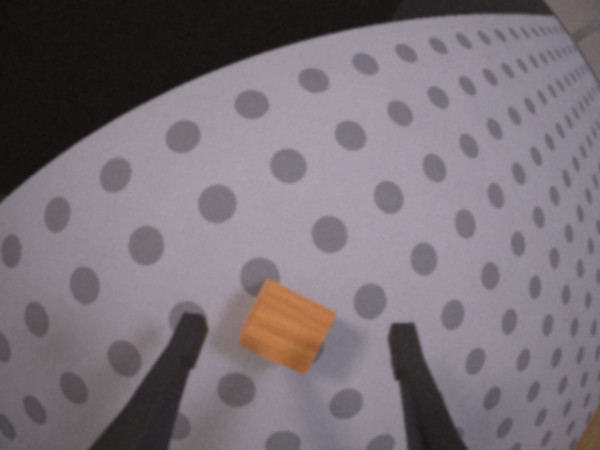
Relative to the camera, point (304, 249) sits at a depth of 7 inches.
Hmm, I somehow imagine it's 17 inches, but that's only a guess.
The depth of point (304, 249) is 7 inches.
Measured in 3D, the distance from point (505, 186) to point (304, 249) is 8 inches.
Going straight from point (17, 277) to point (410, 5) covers 77 inches.
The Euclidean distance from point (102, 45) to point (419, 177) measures 22 inches.
